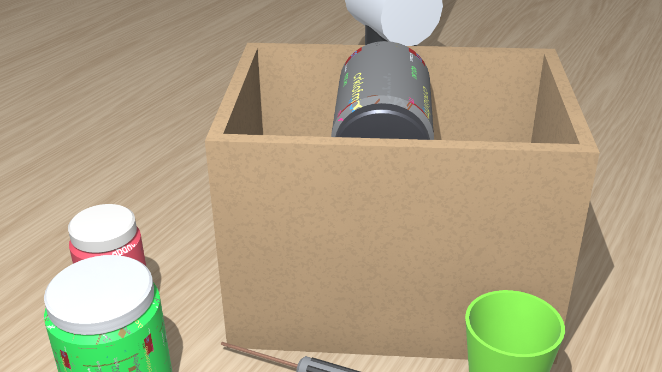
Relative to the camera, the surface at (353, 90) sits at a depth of 25.9 in.
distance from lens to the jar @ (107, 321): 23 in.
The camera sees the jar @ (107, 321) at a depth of 23 in.
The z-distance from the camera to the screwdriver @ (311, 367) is 26.8 in.
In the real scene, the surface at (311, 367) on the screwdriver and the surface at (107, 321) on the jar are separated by 7.4 in, point to point.
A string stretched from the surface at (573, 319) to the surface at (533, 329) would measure 4.6 in.
